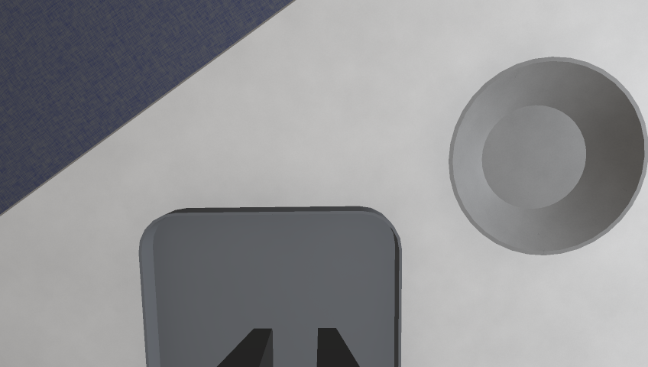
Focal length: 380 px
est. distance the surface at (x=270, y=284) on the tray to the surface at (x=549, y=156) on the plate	24 centimetres
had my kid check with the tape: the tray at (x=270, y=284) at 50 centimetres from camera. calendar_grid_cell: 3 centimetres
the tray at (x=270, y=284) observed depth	50 centimetres
